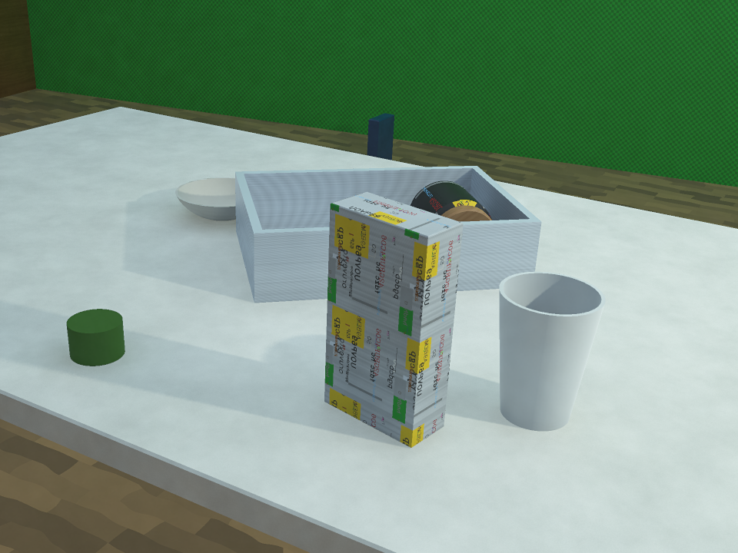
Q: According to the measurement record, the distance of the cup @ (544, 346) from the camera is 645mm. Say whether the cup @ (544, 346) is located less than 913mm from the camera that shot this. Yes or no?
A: yes
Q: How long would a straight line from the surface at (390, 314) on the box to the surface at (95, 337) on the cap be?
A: It comes to 269mm.
